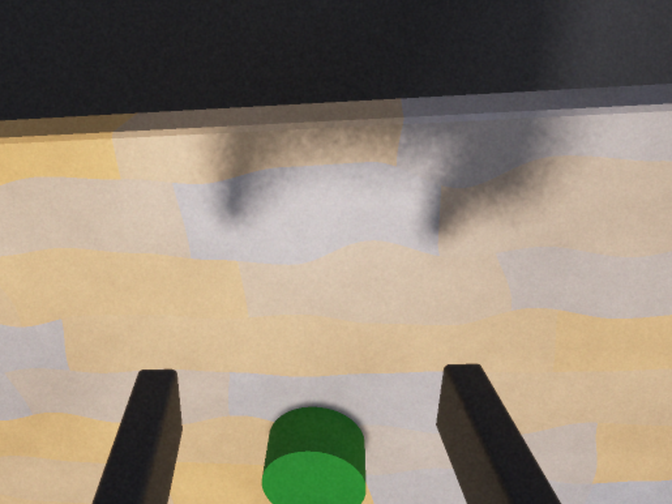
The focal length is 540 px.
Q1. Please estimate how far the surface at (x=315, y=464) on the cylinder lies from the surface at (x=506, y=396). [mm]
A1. 95 millimeters

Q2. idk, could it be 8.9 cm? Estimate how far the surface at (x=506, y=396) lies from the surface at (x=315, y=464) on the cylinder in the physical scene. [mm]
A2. 95 millimeters

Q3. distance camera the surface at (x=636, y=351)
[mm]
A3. 250 millimeters

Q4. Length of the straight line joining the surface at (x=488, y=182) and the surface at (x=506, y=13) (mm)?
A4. 717 millimeters

